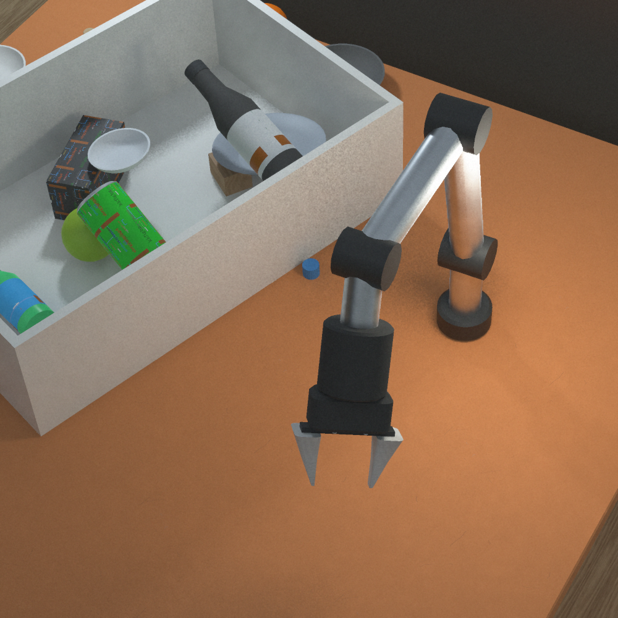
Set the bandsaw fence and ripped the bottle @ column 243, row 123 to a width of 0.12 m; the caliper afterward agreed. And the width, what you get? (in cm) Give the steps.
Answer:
Physical span ≈ 12.0 cm, as given
So the width is 12.0 cm.
